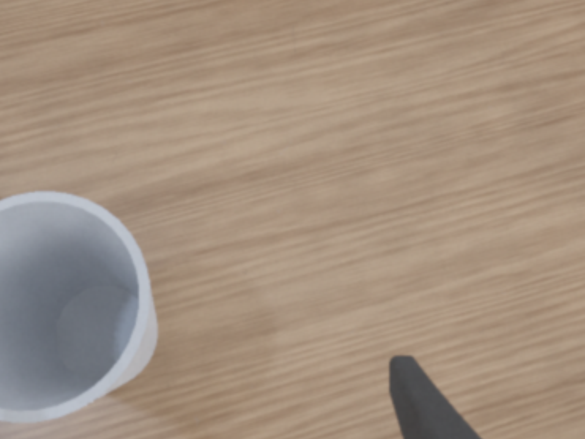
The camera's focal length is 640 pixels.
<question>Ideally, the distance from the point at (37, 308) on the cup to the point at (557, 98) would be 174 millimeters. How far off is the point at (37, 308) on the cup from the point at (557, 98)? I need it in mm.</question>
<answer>262</answer>
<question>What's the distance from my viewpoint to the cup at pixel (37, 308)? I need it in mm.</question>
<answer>250</answer>
